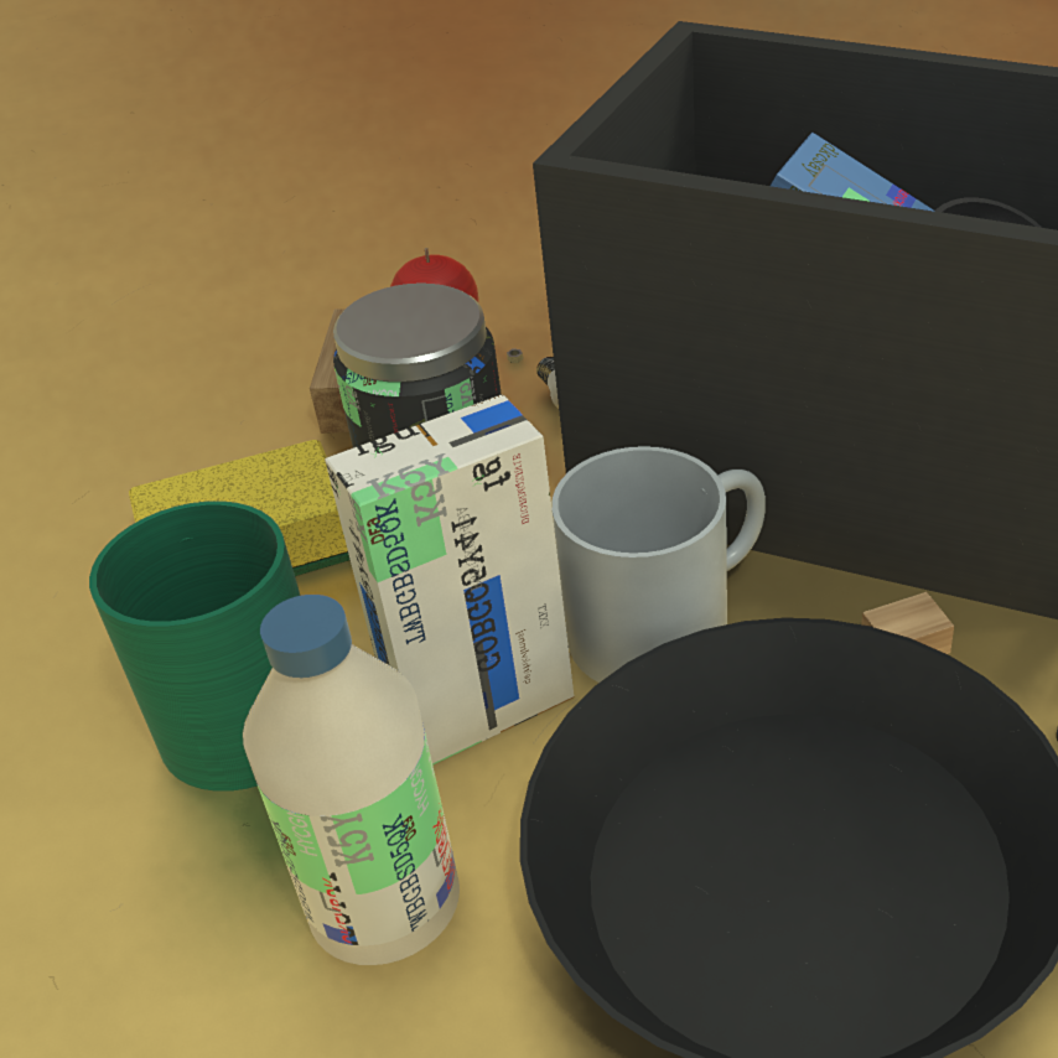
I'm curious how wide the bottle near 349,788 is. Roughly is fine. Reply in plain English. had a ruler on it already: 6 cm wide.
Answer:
The width across the bottle near 349,788 works out to 6 cm.
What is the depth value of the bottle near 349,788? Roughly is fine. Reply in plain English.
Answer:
Seen from the camera, the bottle near 349,788 lies at a depth of 48 cm.
